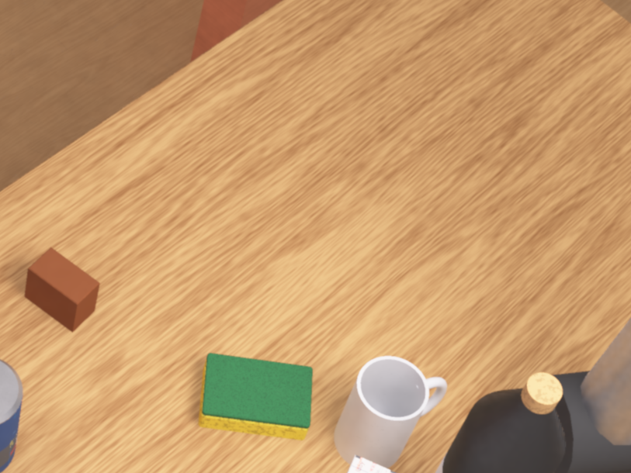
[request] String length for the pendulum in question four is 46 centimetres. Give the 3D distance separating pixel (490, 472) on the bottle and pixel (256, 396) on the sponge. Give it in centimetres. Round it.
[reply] 31 centimetres
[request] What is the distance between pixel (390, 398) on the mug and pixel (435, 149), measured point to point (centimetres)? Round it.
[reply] 36 centimetres
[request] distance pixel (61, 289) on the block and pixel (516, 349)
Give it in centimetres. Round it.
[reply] 48 centimetres
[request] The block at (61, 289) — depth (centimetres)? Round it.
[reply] 166 centimetres
